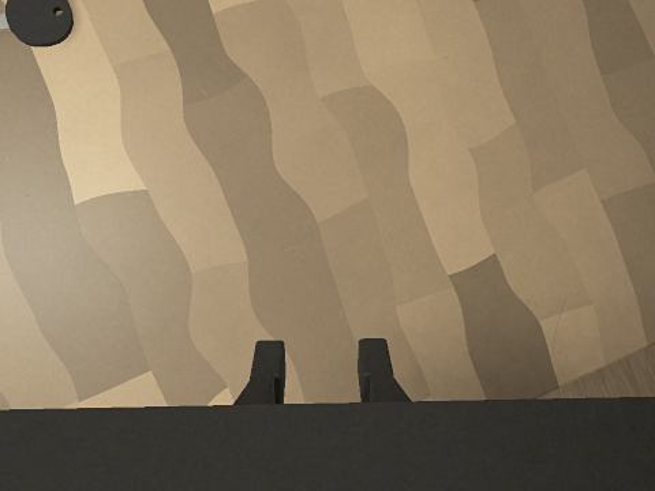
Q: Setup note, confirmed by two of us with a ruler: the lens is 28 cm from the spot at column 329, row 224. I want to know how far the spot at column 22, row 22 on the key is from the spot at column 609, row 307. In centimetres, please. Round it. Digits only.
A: 33
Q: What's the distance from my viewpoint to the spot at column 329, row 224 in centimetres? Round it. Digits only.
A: 28
